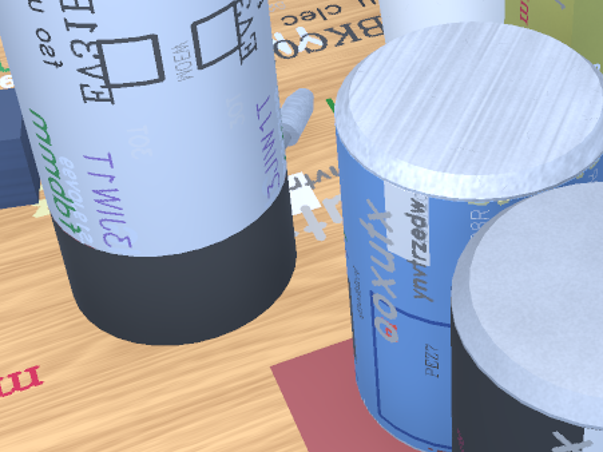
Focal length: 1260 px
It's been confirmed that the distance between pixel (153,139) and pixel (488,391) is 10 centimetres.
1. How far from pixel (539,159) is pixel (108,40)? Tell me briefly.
It comes to 8.5 centimetres.
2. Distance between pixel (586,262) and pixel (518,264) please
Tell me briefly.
It comes to 1.1 centimetres.
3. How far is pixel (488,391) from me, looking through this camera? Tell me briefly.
It's 18.9 centimetres away.
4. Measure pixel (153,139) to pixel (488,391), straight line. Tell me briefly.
Straight line: 10 centimetres.
